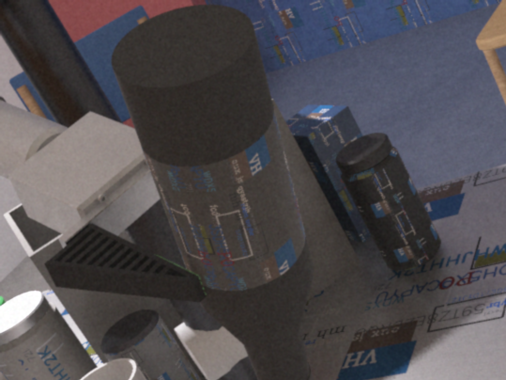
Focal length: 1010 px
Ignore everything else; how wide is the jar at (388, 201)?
2.5 inches
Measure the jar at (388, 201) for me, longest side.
6 inches
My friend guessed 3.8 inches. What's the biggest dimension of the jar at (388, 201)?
6 inches
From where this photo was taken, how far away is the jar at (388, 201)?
41.1 inches
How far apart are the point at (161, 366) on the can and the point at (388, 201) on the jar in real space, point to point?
11.2 inches
